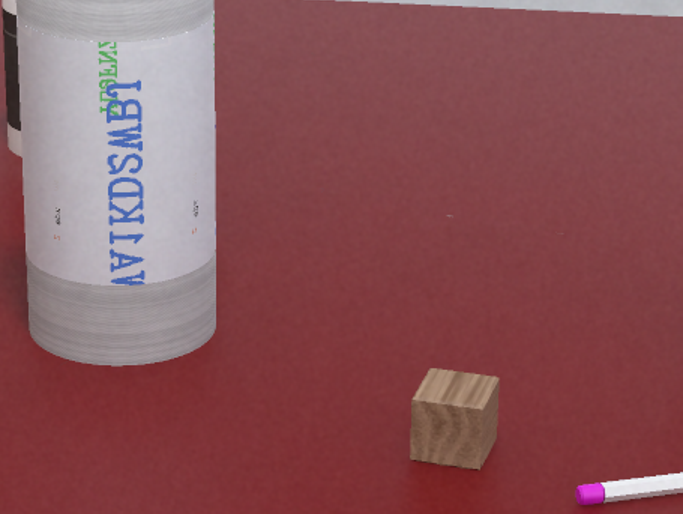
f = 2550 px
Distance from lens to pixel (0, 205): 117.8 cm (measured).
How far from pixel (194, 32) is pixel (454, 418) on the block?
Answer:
18.2 cm
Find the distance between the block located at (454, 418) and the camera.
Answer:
That's 94.2 cm.
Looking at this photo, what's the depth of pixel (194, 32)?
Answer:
It's 98.7 cm away.
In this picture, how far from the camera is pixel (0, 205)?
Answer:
The answer is 117.8 cm.
